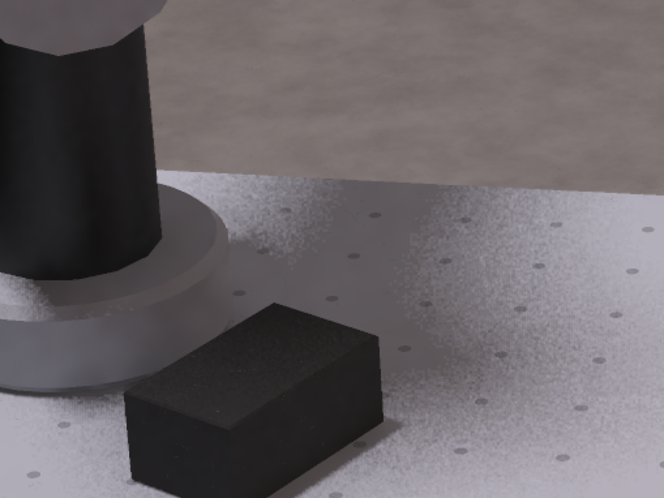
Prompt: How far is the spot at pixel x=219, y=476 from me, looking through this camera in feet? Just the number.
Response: 4.3

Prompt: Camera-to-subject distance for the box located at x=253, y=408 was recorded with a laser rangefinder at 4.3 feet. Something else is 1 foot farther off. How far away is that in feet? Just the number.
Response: 5.3

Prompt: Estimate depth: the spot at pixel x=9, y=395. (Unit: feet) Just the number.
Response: 4.6

